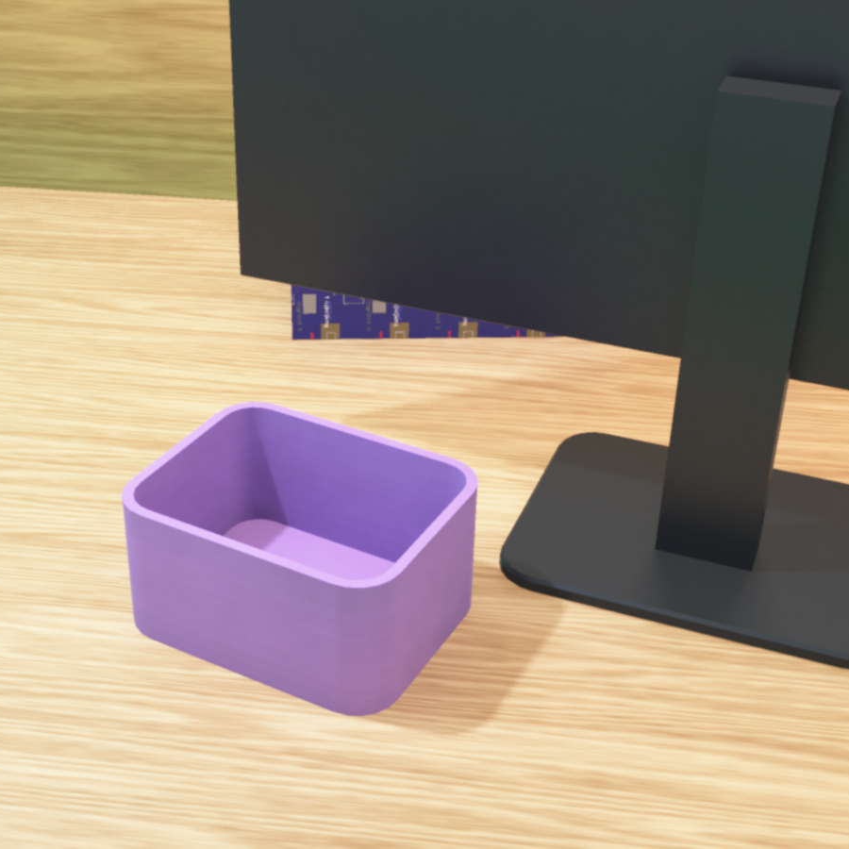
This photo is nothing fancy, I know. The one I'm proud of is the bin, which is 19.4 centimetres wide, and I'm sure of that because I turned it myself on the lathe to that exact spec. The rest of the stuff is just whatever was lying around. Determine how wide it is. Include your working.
Physical size ~ 19.4 cm, as given
No estimate is needed, so the answer is 19.4 cm.
